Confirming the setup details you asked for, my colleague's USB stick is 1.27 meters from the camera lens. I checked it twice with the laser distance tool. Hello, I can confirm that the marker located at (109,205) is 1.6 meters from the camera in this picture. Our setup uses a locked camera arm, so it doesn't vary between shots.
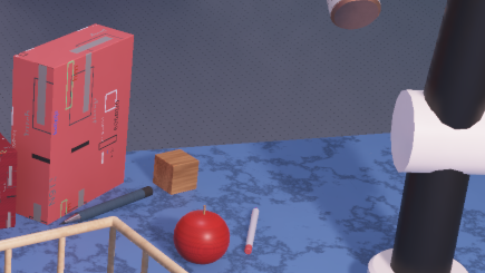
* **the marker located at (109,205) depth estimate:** 1.6 meters
